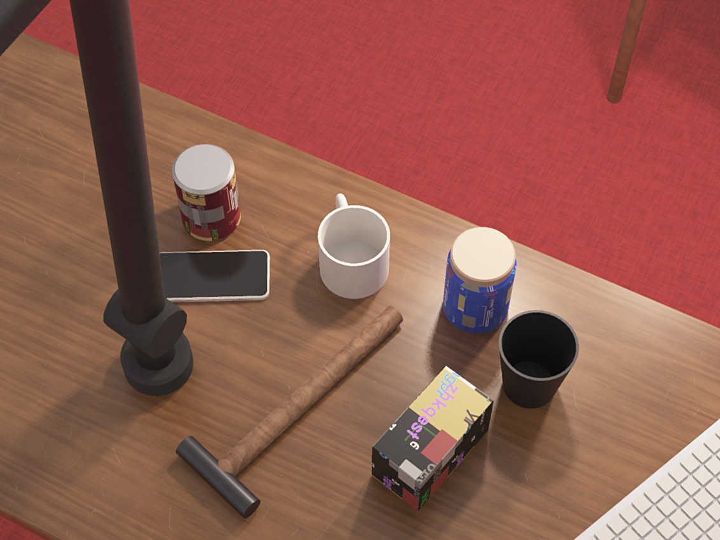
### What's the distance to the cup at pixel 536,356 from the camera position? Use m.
roughly 1.55 m

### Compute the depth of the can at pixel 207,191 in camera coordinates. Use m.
roughly 1.56 m

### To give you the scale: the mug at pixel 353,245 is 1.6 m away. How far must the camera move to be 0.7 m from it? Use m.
0.9 m

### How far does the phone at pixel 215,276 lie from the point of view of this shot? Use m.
roughly 1.57 m

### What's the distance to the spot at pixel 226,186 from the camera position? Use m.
roughly 1.53 m

